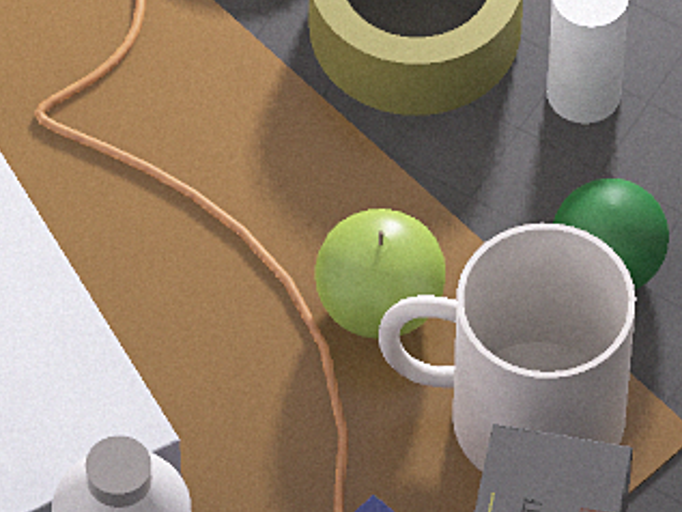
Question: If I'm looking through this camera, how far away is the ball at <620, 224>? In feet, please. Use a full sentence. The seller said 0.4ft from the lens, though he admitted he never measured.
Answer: The ball at <620, 224> is at a depth of 9.4ft.

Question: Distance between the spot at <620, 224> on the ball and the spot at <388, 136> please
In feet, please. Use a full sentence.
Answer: From the spot at <620, 224> on the ball to the spot at <388, 136> it is 0.5ft.

